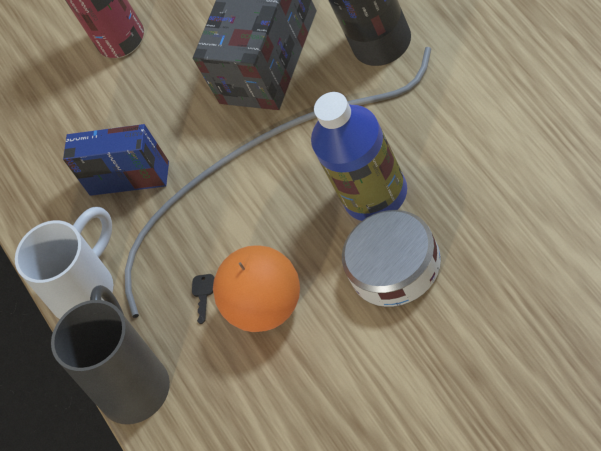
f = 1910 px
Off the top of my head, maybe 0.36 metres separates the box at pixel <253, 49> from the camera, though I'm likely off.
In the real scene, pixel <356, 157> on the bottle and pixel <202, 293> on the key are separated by 0.21 metres, point to point.
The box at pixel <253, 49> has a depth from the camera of 1.81 metres.
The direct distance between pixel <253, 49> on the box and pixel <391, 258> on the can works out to 0.26 metres.
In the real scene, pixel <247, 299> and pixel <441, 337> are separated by 0.17 metres, point to point.
